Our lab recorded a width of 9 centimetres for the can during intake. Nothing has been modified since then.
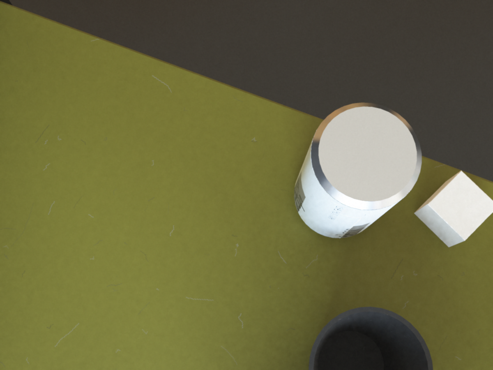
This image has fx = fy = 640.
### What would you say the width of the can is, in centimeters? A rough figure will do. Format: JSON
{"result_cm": 9}

